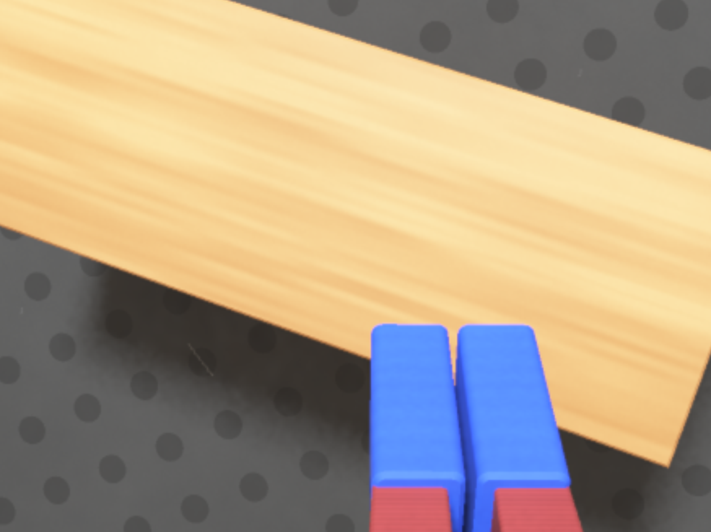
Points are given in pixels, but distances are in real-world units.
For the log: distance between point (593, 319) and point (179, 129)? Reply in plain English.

8.2 cm

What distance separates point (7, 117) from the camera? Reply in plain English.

Somewhere near 19.6 cm.

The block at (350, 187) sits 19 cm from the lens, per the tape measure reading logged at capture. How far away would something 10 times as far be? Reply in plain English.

Going by the figure you gave, it's 190 cm.

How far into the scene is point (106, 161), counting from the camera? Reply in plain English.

19.9 cm.

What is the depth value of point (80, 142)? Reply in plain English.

The depth is 19.9 cm.

